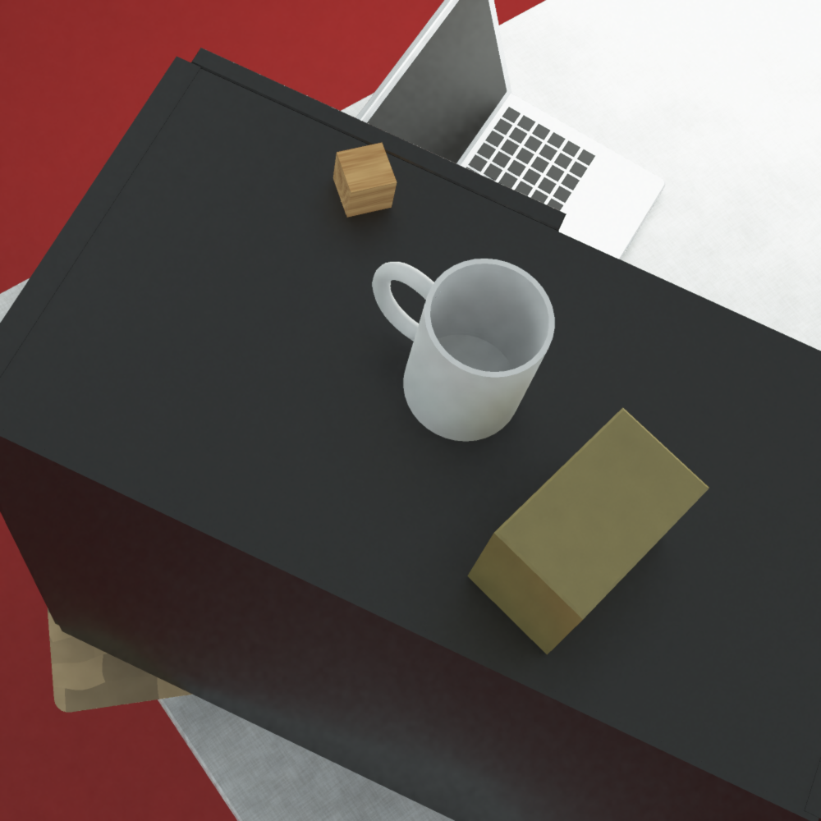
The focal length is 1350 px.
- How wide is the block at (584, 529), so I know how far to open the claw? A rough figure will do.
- I'd estimate 6 cm.
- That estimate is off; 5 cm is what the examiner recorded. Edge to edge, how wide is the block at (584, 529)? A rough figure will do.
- You said it's 5 cm.
